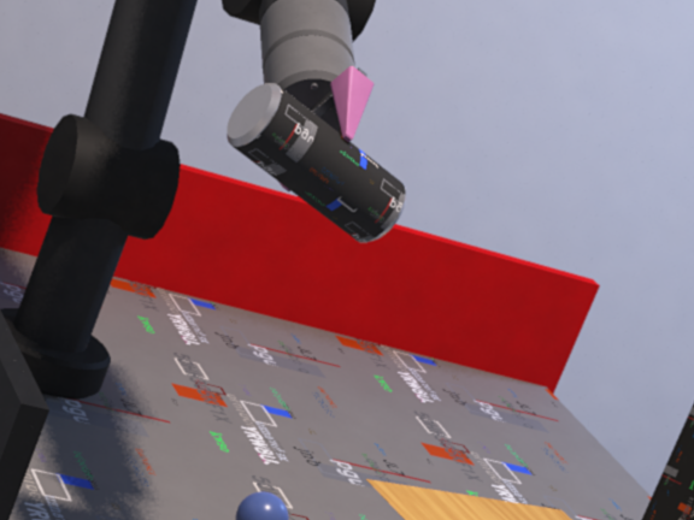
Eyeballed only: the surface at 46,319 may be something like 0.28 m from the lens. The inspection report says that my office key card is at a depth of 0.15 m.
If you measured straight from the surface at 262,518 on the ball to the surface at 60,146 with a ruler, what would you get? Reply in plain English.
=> About 0.38 m.
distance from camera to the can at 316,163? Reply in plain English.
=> The can at 316,163 sits about 1.63 m away.
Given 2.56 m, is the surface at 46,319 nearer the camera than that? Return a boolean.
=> True
